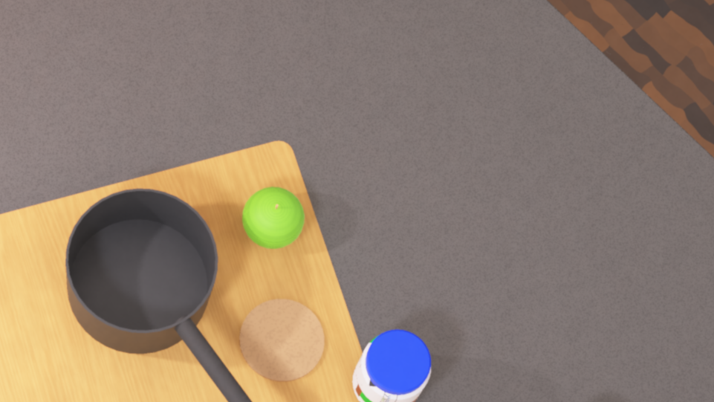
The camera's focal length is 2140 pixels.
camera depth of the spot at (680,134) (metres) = 2.6
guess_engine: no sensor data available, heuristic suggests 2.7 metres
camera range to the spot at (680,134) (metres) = 2.6
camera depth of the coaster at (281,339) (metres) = 2.5
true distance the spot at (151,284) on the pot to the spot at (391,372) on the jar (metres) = 0.3
